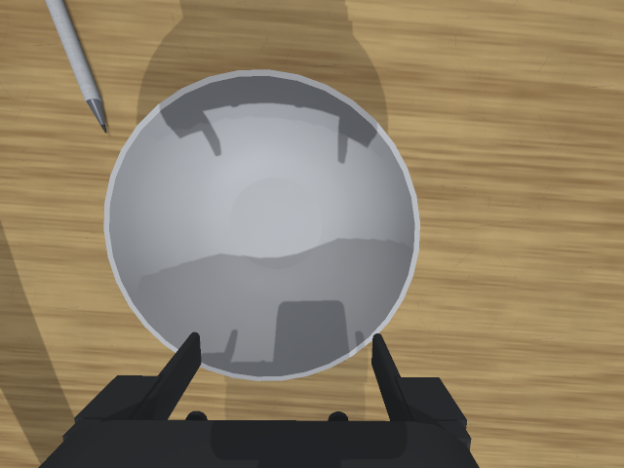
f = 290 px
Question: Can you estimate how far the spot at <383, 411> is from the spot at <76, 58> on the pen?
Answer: Approx. 36 cm

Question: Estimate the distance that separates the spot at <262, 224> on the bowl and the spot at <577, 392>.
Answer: Approx. 31 cm

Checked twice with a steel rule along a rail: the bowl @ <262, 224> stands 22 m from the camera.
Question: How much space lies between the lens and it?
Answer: I think there's been a mix-up: it looks like 22 cm, not 22 m.

